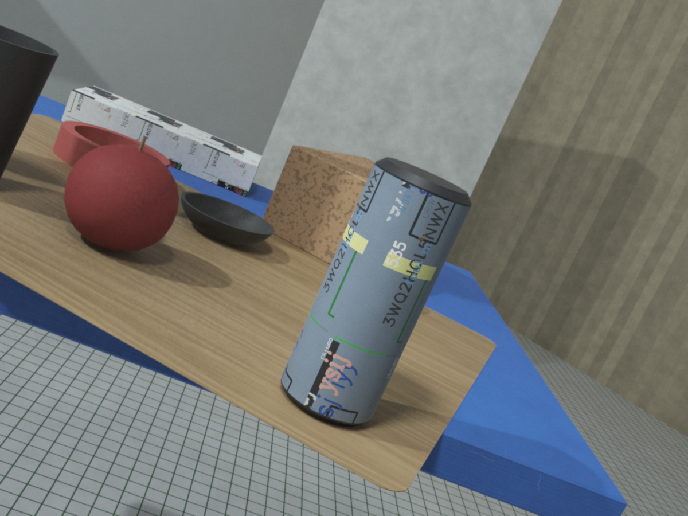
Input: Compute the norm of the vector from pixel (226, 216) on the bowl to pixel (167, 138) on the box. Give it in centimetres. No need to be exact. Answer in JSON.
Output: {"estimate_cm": 18}
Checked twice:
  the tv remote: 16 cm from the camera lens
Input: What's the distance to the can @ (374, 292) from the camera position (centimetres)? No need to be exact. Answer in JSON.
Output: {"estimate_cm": 41}
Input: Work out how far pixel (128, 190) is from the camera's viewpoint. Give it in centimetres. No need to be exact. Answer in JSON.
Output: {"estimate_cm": 50}
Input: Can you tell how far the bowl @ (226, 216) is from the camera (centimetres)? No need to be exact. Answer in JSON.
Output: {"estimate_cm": 71}
